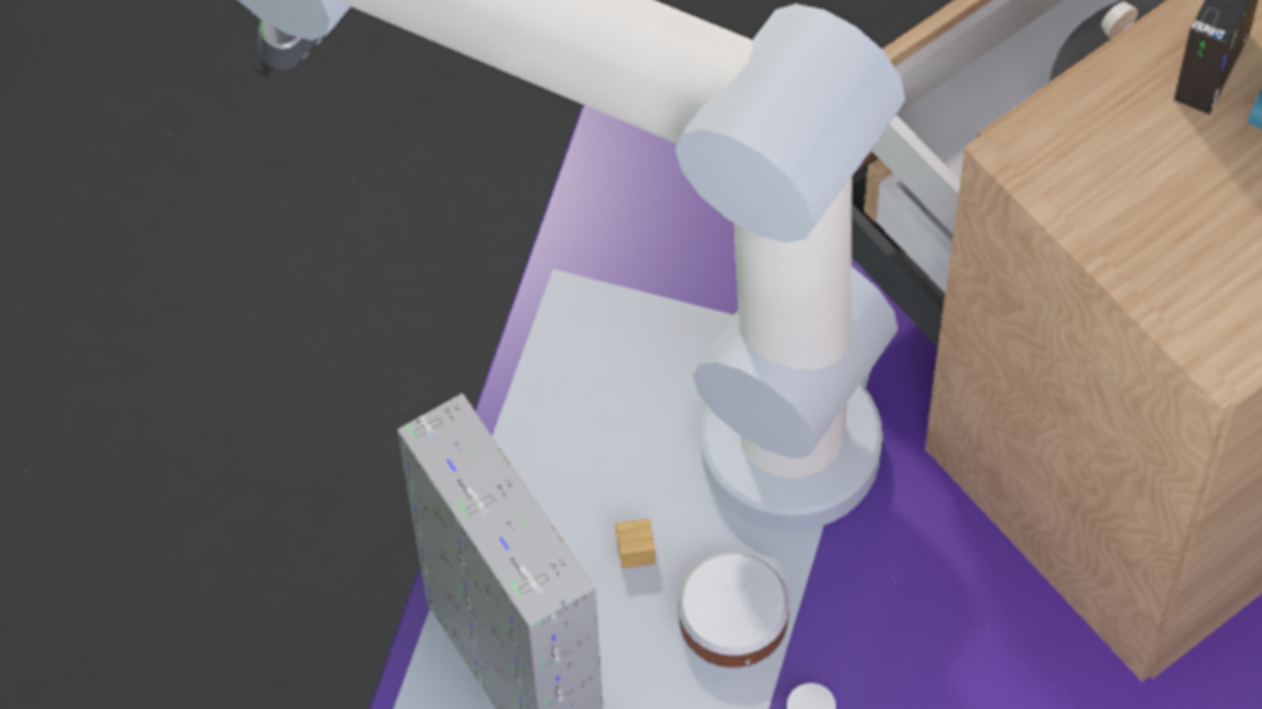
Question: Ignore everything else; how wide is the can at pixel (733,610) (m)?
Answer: 0.08 m

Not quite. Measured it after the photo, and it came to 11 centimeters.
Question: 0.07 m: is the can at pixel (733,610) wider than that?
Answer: yes

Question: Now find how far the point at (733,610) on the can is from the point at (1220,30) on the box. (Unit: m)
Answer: 0.82 m

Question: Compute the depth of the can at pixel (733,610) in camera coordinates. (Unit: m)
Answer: 3.32 m

